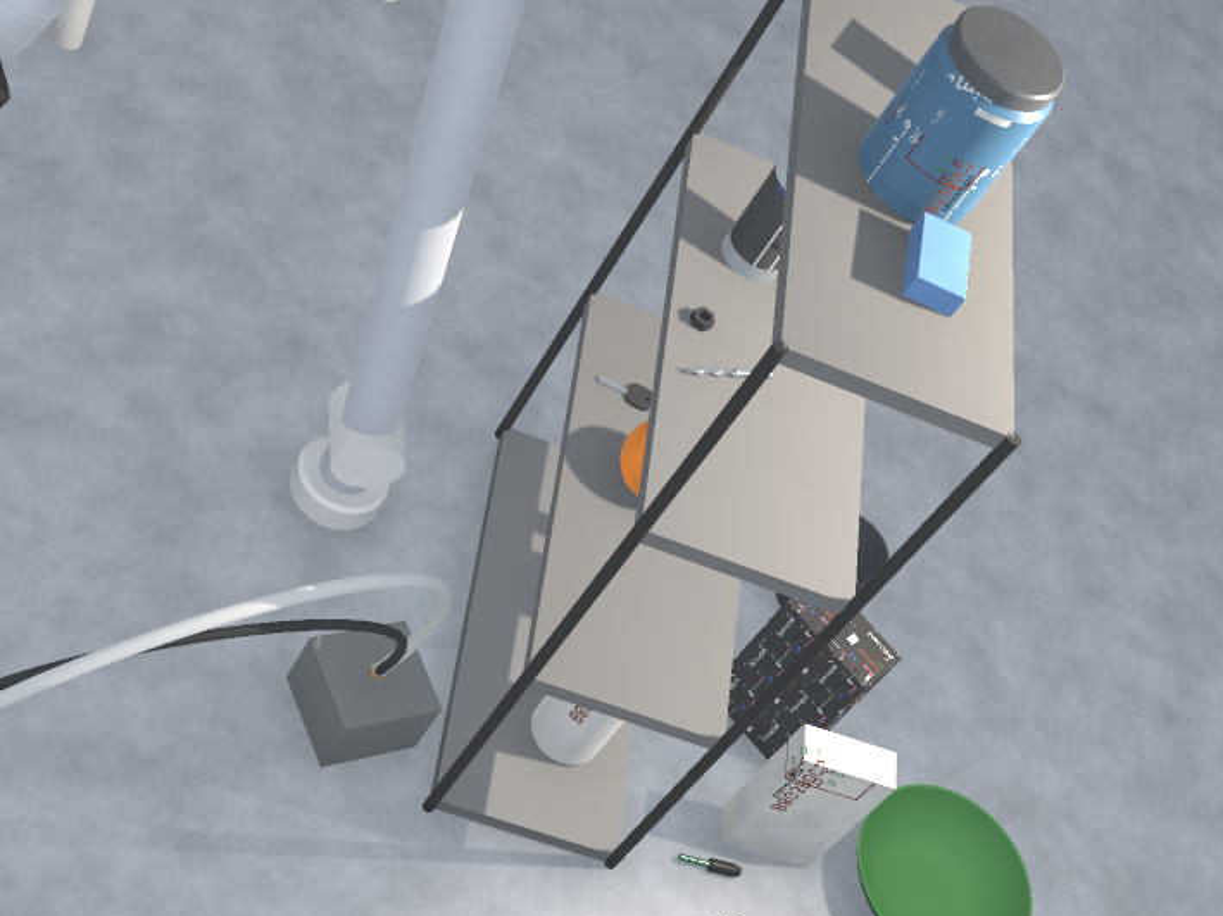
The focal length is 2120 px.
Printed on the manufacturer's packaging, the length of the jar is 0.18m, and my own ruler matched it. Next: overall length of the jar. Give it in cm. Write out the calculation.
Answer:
Real span = 18.0 cm (as stated)
Answer: 18.0 cm
